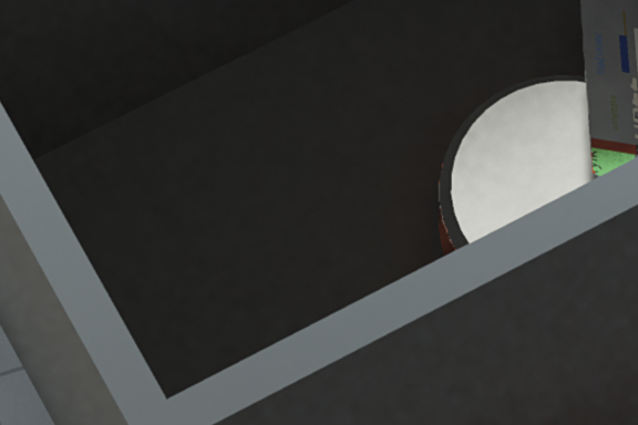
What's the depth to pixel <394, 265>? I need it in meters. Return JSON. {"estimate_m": 1.28}
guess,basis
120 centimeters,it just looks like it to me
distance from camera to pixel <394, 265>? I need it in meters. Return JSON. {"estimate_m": 1.28}
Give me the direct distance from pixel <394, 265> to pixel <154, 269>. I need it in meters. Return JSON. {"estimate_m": 0.08}
